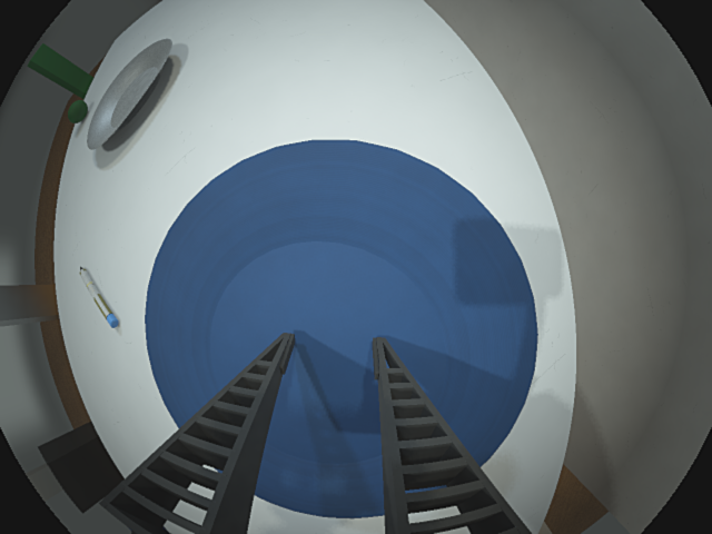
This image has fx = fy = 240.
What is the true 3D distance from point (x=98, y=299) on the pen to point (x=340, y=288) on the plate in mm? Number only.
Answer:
239
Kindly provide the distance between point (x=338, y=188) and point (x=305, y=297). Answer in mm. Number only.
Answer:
59
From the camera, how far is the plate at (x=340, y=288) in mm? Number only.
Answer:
125
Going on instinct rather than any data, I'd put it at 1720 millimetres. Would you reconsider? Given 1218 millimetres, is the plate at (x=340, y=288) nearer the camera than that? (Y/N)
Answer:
Y
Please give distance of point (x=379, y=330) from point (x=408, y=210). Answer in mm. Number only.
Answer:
63
